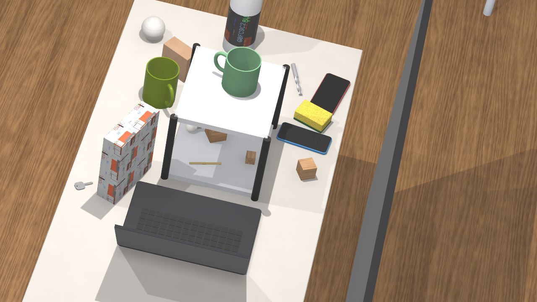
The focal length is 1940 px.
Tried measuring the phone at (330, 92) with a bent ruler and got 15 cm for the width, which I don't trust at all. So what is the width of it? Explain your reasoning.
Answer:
Distance from the camera ≈ 534.4 cm
Edge pixels: (319, 85), (342, 98)
Size in pixels = sqrt((342 - 319)^2 + (98 - 85)^2) = 26 px
Real size = distance from the camera * size in pixels / focal length = 534.4 * 26 / 1940 = 7.2 cm
